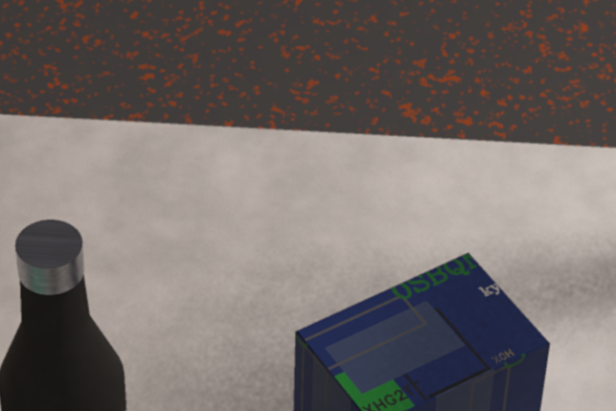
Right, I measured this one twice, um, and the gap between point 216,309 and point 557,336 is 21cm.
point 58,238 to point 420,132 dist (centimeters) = 141
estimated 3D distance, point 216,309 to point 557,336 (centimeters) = 21
